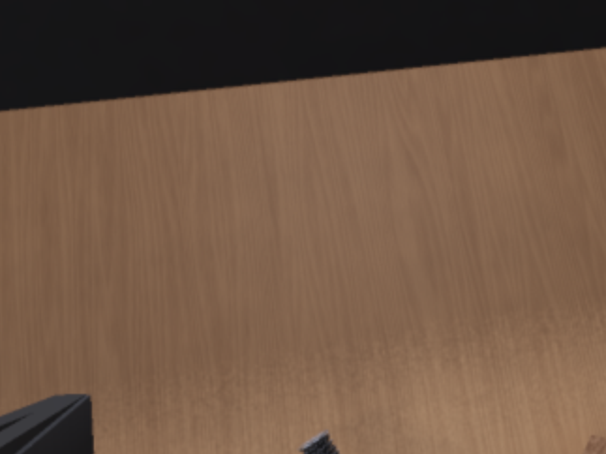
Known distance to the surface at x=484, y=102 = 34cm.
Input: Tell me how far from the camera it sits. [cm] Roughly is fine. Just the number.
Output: 34
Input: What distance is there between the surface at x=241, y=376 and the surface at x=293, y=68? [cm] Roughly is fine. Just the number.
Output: 51
